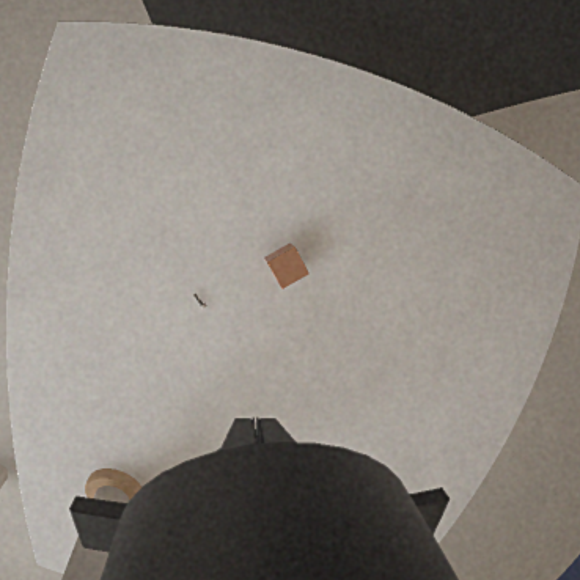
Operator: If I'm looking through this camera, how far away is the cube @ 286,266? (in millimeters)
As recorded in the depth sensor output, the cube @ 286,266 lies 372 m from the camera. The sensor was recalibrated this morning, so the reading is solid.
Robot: Roughly 372 millimeters. The 372 m figure must have the wrong number or unit.
